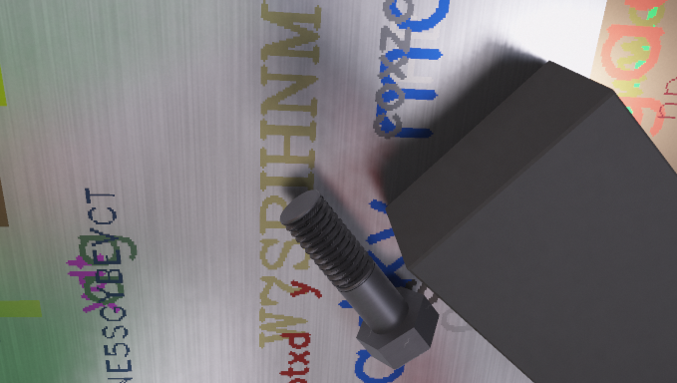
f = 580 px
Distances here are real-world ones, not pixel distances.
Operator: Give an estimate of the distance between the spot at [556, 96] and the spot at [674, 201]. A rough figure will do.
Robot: approx 2 inches
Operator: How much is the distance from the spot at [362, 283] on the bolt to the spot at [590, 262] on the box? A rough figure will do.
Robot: Roughly 3 inches in a straight line.
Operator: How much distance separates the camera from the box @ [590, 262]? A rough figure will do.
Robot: Roughly 7 inches.
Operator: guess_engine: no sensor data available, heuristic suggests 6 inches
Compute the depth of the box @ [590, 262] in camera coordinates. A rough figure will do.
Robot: 7 inches or so.
